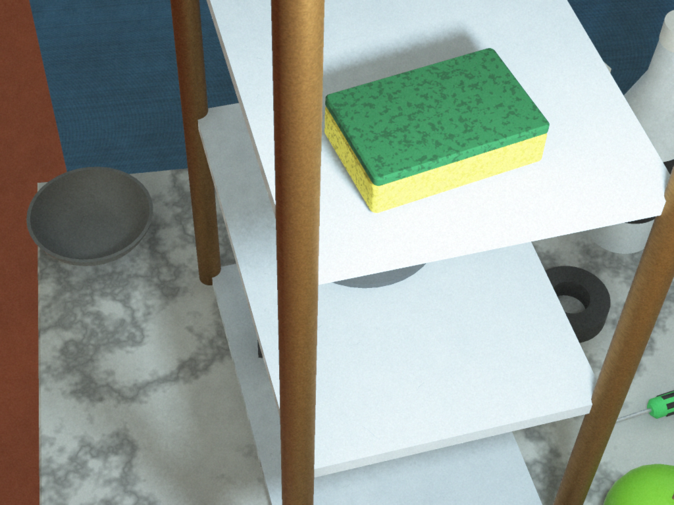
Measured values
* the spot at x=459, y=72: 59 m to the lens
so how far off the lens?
It looks closer to 59.3 centimeters, so I'd double-check that 59 m.
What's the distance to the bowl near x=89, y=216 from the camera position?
around 105 centimeters
